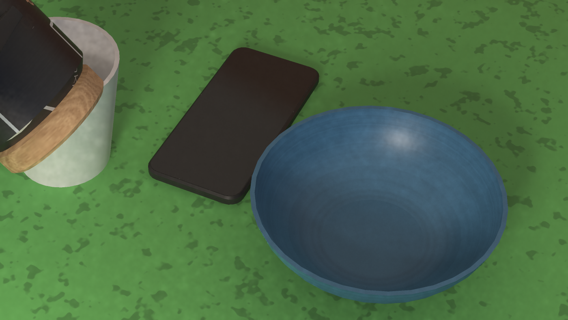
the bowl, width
161 millimetres
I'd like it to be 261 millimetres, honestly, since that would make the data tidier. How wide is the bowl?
161 millimetres
